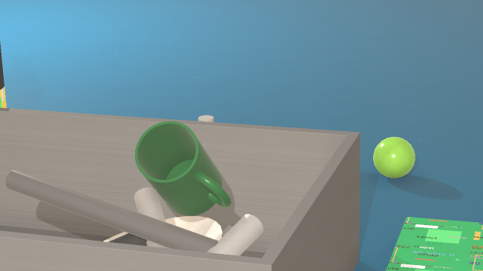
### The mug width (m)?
0.07 metres

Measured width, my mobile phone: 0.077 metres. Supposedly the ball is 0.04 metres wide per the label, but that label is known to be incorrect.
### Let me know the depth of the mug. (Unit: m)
1.43 metres

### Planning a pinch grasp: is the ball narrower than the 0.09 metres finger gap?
Yes

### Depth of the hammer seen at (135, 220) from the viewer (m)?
1.32 metres

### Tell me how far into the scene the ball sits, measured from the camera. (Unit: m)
1.78 metres

